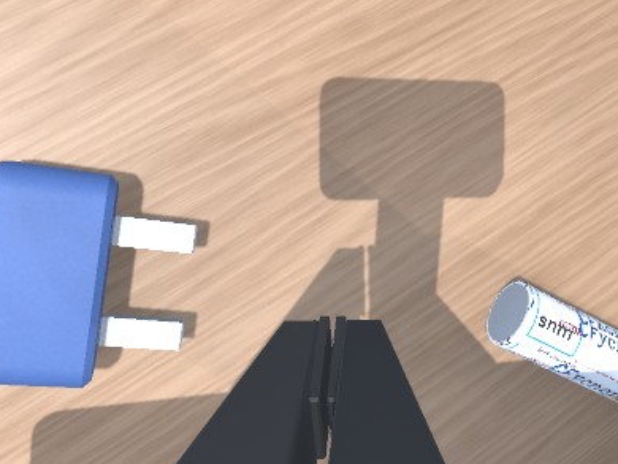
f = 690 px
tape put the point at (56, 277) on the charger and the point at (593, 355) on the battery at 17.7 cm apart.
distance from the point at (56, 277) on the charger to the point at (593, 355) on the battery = 17.7 cm
